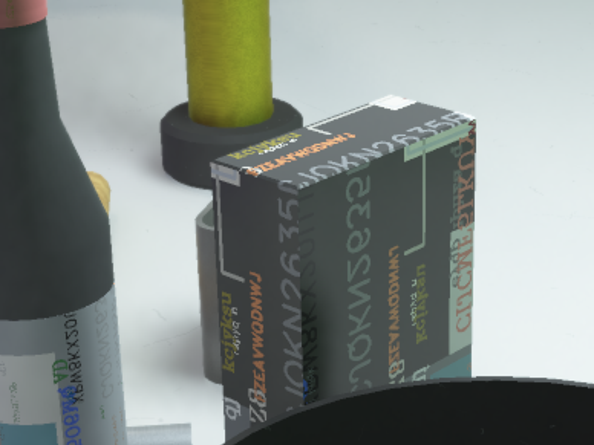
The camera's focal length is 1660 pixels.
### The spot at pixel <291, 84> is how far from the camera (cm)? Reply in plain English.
Its depth is about 119.7cm.

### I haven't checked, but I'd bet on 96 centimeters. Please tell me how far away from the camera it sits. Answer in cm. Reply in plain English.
Somewhere near 119.7cm.

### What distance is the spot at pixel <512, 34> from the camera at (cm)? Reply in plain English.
Roughly 130.2cm.

